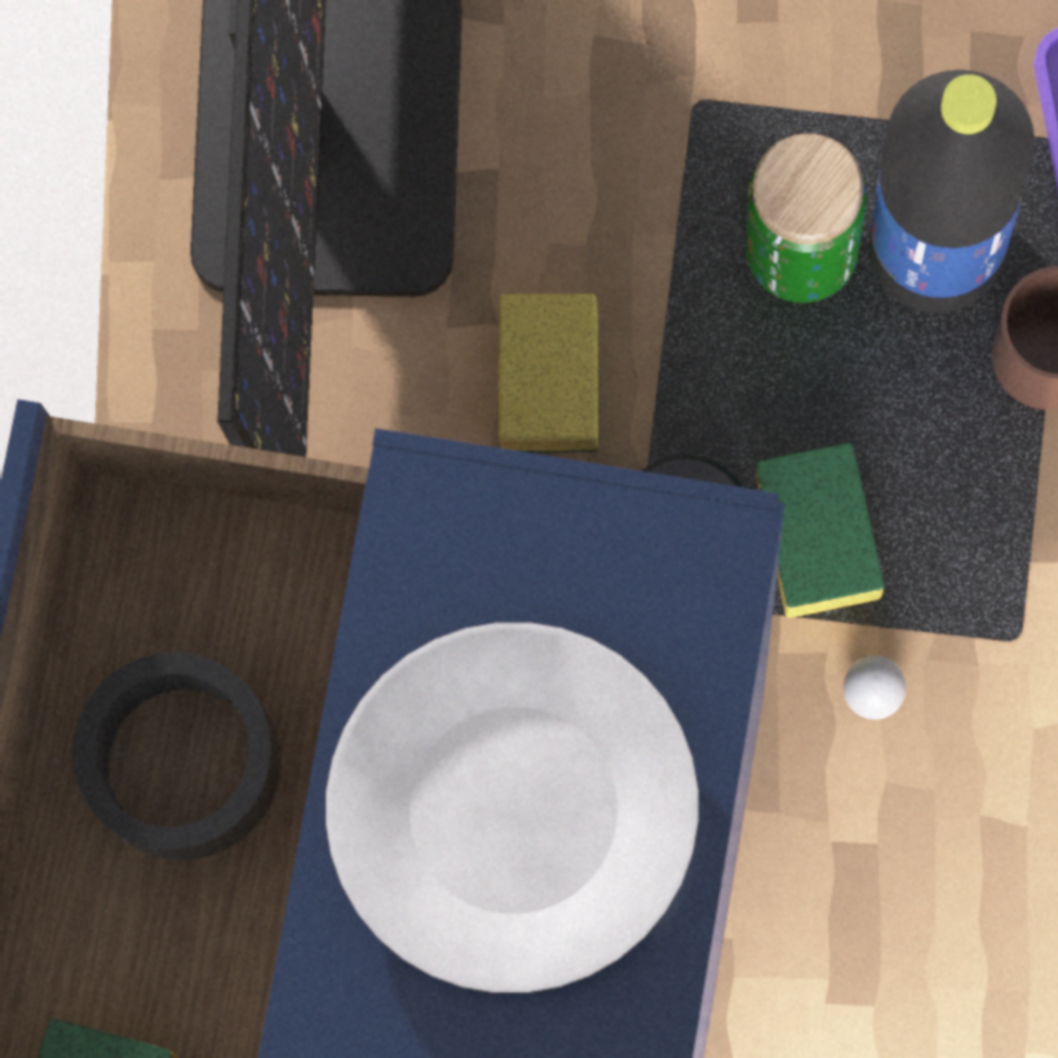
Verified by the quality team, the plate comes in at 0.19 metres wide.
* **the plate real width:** 0.19 metres
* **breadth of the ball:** 0.04 metres
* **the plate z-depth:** 2.01 metres
